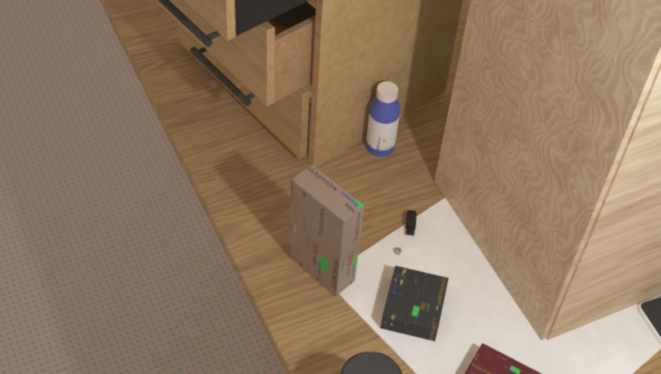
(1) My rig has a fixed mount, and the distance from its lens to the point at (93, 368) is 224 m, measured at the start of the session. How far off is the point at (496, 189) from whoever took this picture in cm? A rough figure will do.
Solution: 130 centimeters
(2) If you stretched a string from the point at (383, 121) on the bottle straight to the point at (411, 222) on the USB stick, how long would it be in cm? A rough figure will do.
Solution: 15 centimeters
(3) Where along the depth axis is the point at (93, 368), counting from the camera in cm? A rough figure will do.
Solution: That 224 m doesn't fit this picture. I'd estimate 224 centimeters.
